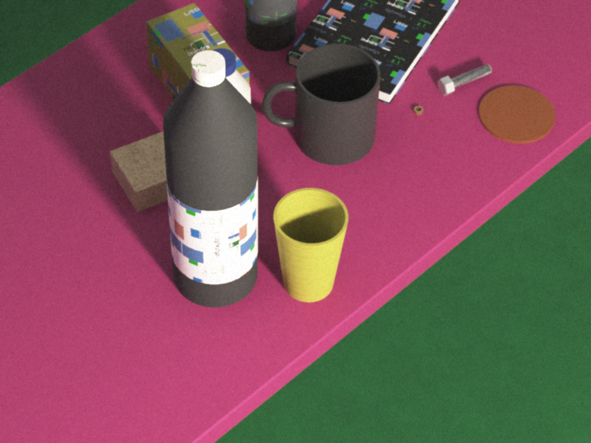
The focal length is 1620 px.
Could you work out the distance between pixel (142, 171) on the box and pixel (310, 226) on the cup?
0.2 m
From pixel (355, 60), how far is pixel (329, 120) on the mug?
0.09 m
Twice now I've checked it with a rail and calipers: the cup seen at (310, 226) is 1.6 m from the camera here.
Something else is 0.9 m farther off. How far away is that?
2.5 m
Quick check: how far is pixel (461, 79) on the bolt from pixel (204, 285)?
0.41 m
